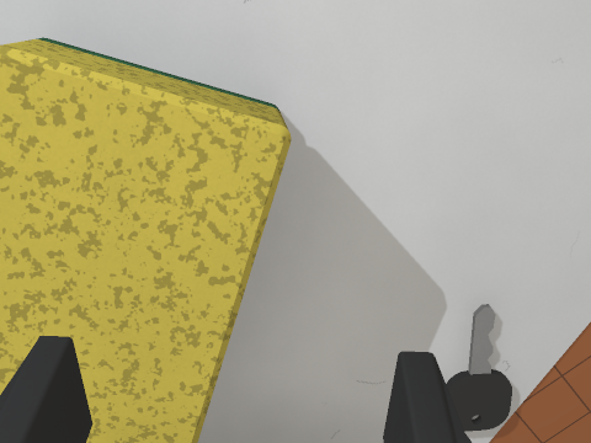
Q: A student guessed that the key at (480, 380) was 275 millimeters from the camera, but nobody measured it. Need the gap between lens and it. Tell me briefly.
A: Looks like 212 millimeters.
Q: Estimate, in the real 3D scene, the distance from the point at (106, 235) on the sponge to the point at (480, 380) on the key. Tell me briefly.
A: They're about 139 millimeters apart.
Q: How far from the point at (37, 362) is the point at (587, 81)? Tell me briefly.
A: Straight line: 167 millimeters.
